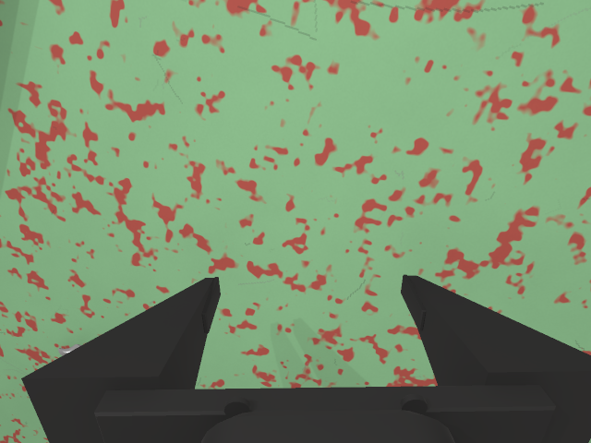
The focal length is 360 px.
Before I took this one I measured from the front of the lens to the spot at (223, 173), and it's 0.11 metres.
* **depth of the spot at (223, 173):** 0.11 metres
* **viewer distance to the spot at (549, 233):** 0.1 metres
